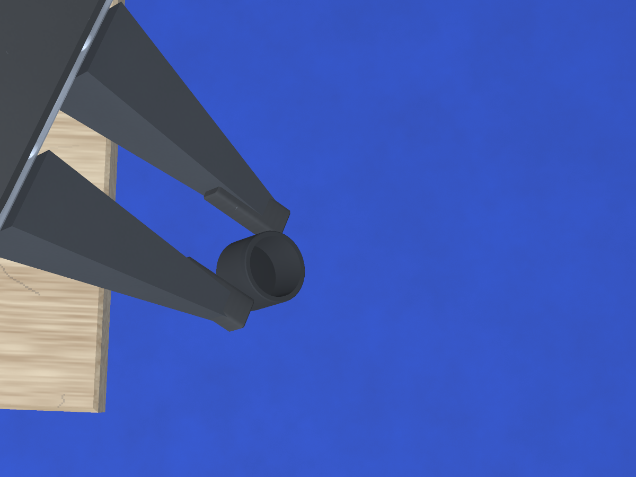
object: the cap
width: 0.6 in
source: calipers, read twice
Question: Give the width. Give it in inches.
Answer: For the cap, the width is 0.6 in.

